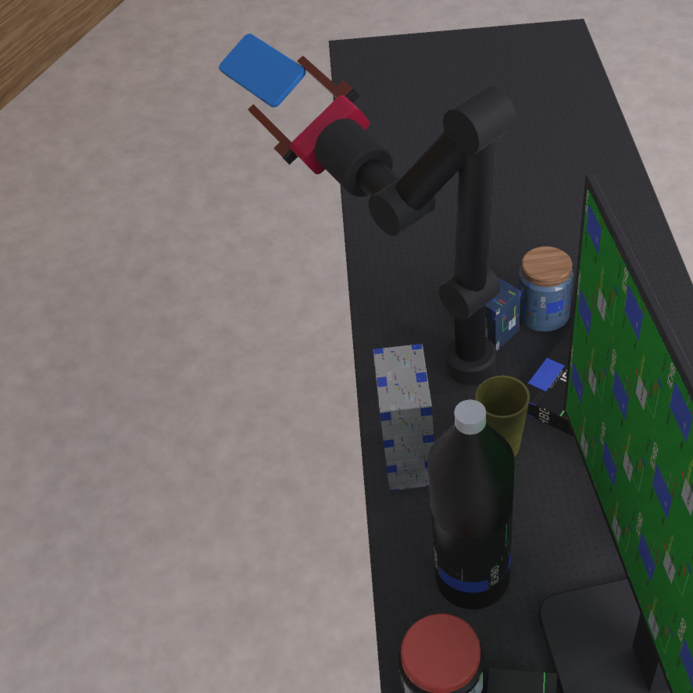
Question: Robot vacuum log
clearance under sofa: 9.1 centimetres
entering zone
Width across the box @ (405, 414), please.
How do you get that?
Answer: Distance ≈ 115.6 cm
Edge pixels: (380, 420), (431, 413)
Apparent size = √((431 − 380)² + (420 − 413)²) = 51 px
Focal length ≈ 1000 px
Physical size = distance × apparent size ÷ focal length = 115.6 × 51 ÷ 1000 = 5.9 cm
